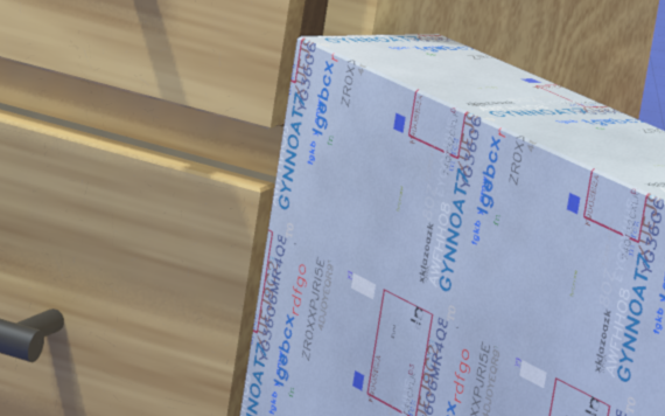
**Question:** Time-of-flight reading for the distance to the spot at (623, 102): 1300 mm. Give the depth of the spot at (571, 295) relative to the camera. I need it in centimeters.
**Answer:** 99.4

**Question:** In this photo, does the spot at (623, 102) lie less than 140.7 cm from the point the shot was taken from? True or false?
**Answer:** true

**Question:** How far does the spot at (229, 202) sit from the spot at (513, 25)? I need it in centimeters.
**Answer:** 12.7

